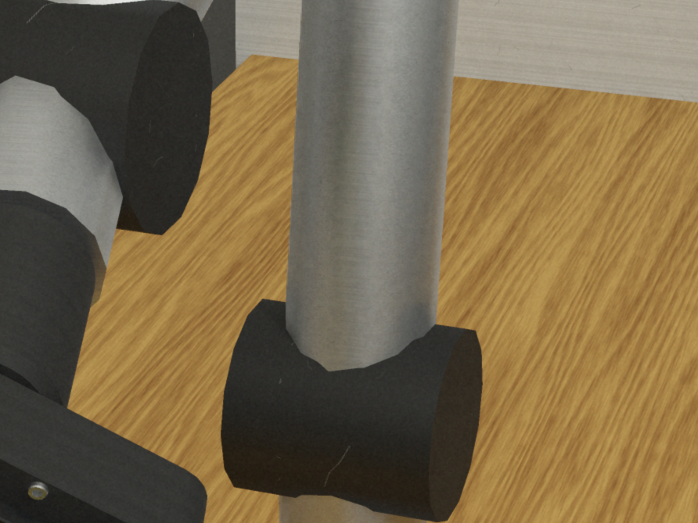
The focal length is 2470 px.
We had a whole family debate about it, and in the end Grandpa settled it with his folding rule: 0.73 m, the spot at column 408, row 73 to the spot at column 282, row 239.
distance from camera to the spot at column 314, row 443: 0.89 m
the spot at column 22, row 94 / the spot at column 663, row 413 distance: 0.7 m
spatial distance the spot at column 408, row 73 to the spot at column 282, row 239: 0.73 m
